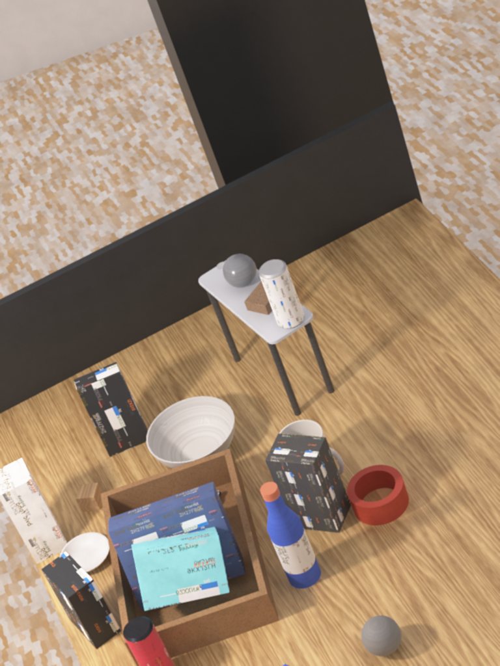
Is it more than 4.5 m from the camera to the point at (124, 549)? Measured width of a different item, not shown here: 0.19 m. No.
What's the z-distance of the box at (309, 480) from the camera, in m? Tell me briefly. Maybe 2.9 m.
